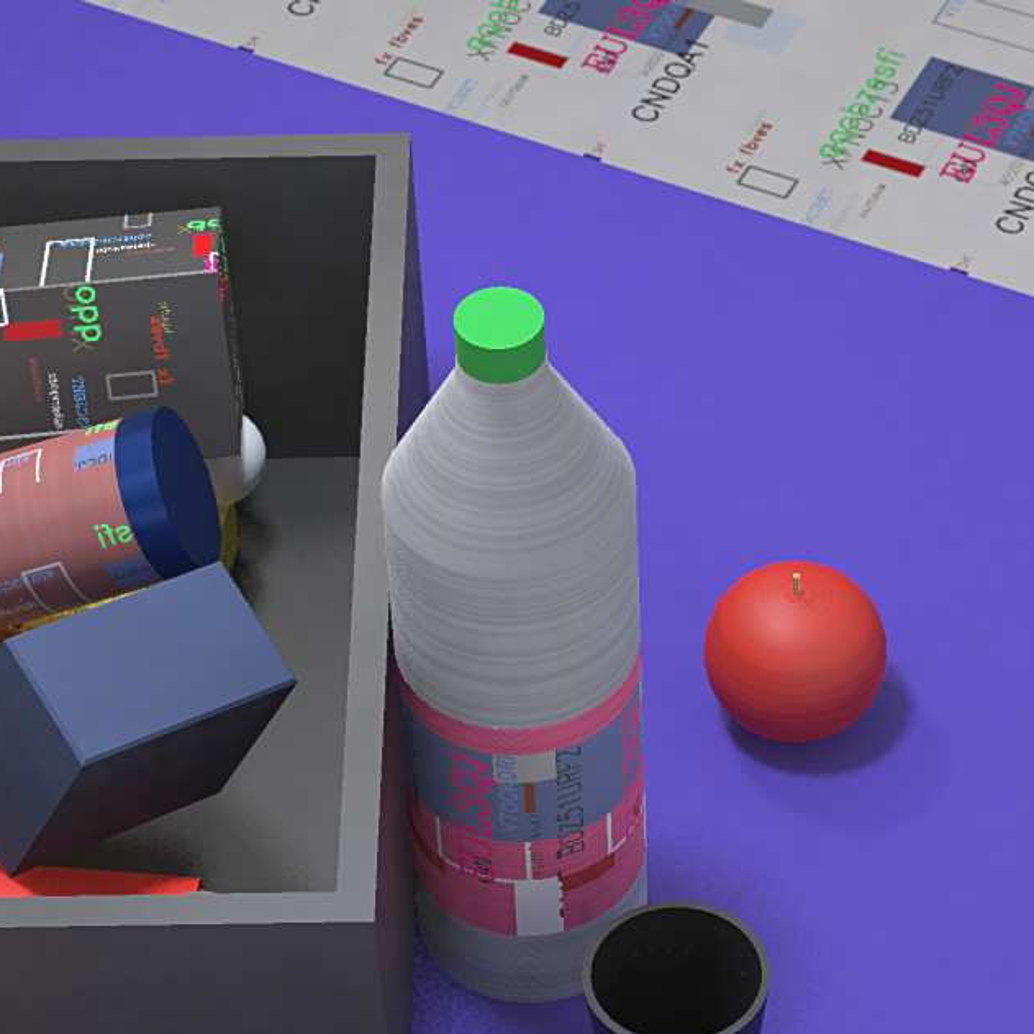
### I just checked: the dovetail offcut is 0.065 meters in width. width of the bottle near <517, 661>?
For the bottle near <517, 661>, the width is 0.09 meters.

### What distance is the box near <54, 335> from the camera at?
The box near <54, 335> has a depth from the camera of 1.67 meters.

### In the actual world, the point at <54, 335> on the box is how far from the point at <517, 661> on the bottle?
The segment joining the point at <54, 335> on the box and the point at <517, 661> on the bottle has a length of 0.28 meters.

